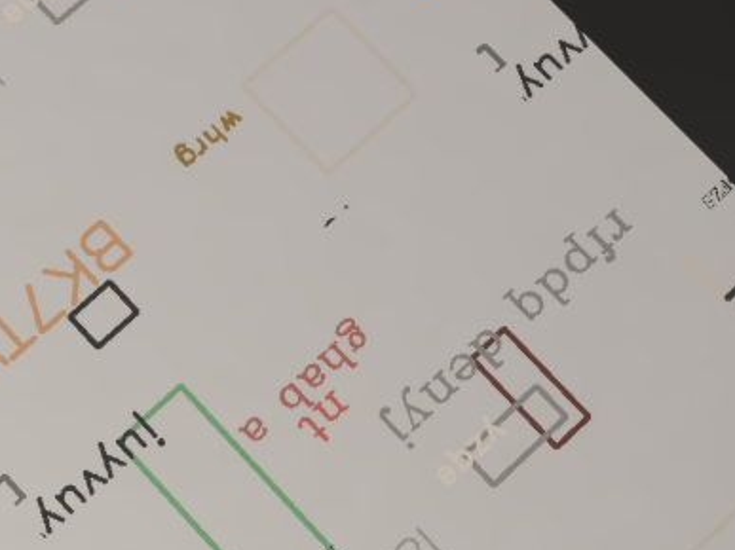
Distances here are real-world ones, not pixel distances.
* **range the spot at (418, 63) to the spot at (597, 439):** 8.8 cm
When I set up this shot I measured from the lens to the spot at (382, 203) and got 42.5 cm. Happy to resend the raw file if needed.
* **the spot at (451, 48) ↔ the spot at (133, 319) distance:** 8.9 cm
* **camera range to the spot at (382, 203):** 42.5 cm
